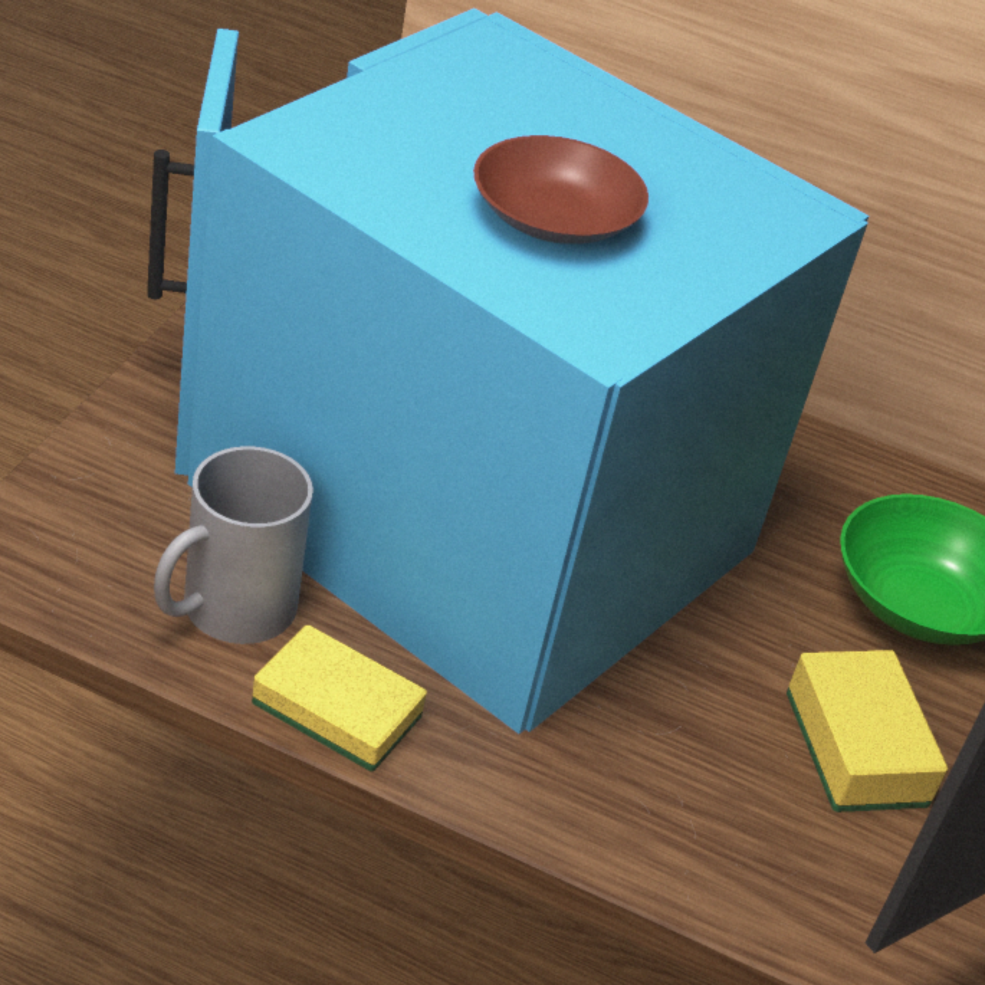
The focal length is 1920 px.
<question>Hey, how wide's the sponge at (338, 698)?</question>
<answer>Just about 0.06 meters.</answer>
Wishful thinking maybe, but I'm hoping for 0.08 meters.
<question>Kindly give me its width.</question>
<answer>It measures about 0.06 meters.</answer>
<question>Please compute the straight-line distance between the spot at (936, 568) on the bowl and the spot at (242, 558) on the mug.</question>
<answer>It comes to 0.53 meters.</answer>
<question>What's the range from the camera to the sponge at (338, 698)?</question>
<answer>Around 1.2 meters.</answer>
